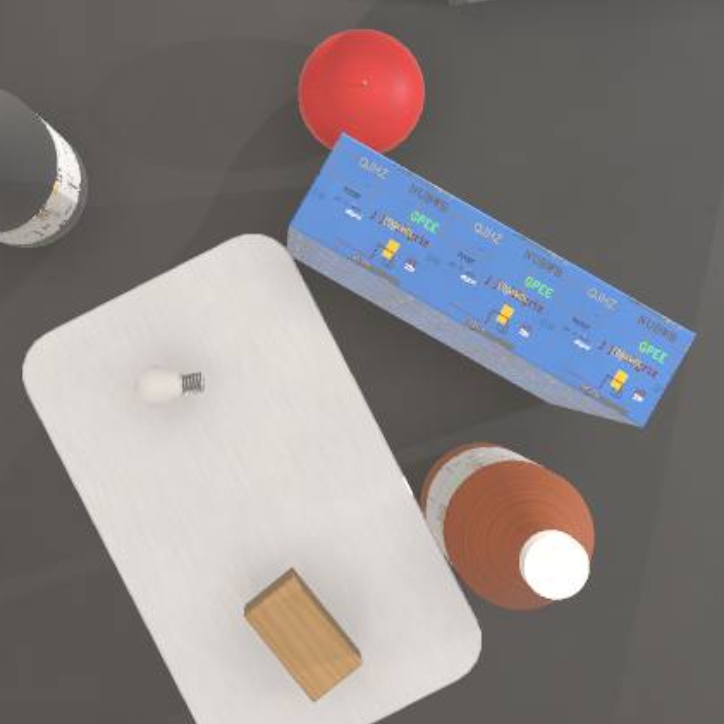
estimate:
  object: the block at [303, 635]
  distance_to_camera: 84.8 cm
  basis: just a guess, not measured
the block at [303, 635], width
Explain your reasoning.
Depth ≈ 90.1 cm
Endpoints: (276, 656), (329, 613)
Apparent size = √((329 − 276)² + (656 − 613)²) = 68 px
Focal length ≈ 1750 px
Physical size = depth × apparent size ÷ focal length = 90.1 × 68 ÷ 1750 = 3.5 cm
